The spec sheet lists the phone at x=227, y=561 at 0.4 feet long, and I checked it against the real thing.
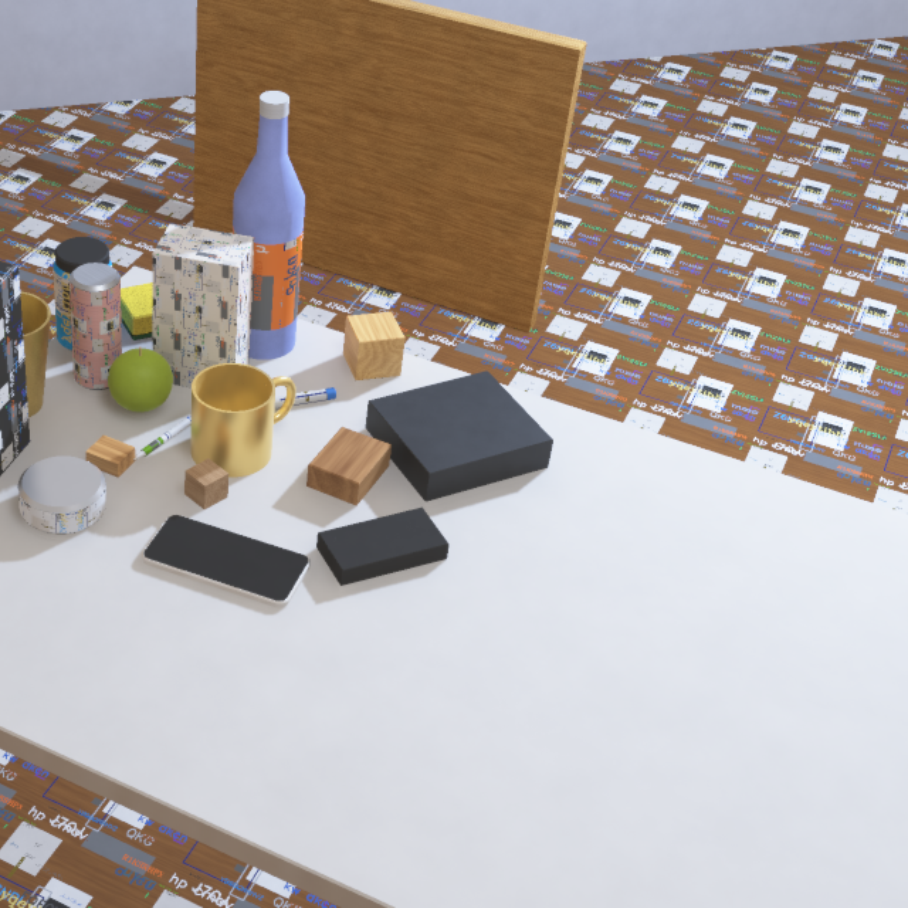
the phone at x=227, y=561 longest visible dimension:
0.4 feet
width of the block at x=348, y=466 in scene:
0.2 feet
